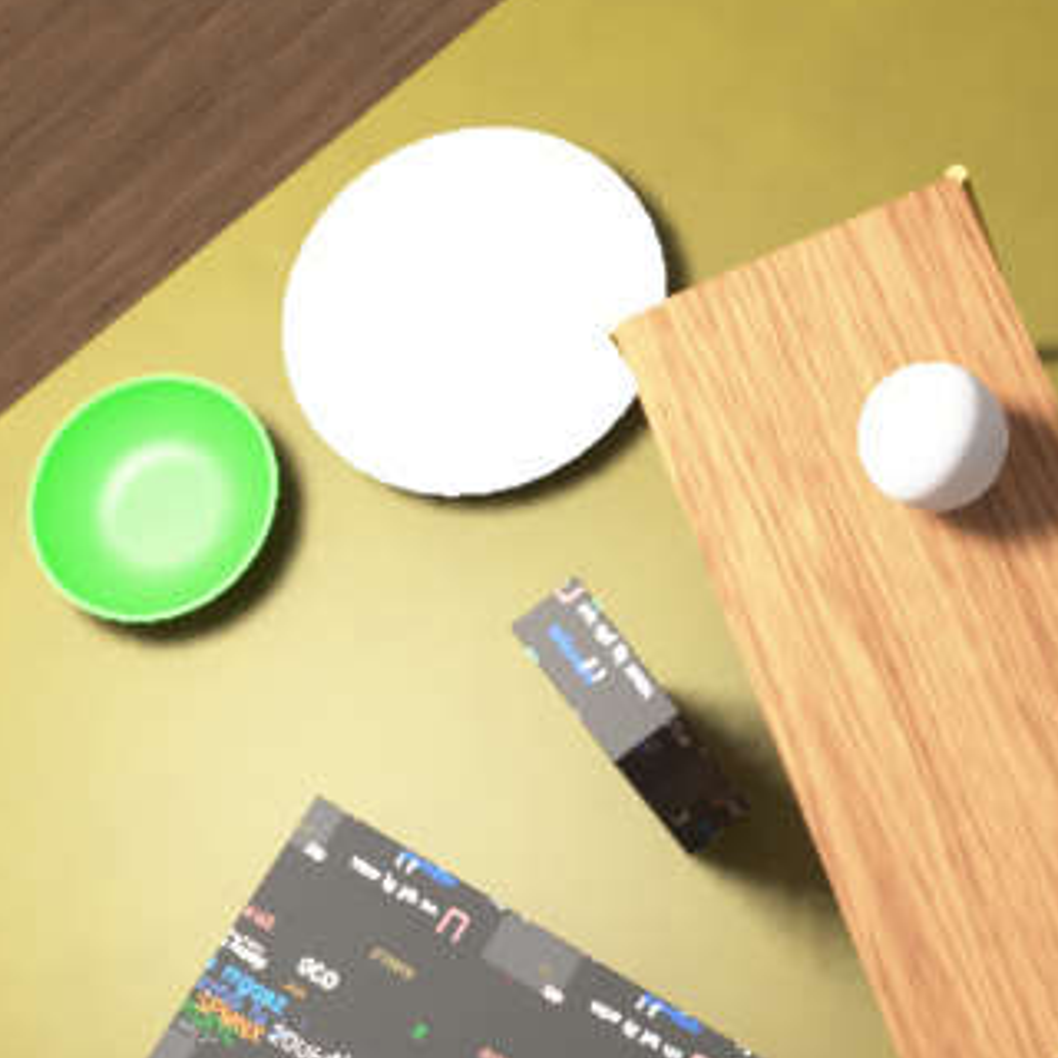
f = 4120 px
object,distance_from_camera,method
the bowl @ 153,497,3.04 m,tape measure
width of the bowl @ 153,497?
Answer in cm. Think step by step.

Distance from the camera ≈ 304.0 cm, as given
Edge pixels: (61, 590), (243, 407)
Span in the image = √((243 - 61)² + (590 - 407)²) = 258 px
True span = distance from the camera × span in the image / focal length = 304.0 × 258 / 4120 = 19.0 cm
